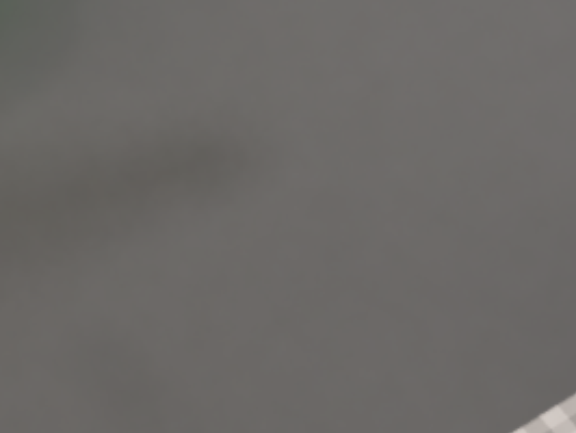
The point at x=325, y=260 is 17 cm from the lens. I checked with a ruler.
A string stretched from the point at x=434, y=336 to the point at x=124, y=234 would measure 6.5 cm.
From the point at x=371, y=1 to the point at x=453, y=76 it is 2.1 cm.
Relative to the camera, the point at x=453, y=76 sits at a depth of 15.5 cm.
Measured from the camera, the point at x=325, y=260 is 17 cm away.
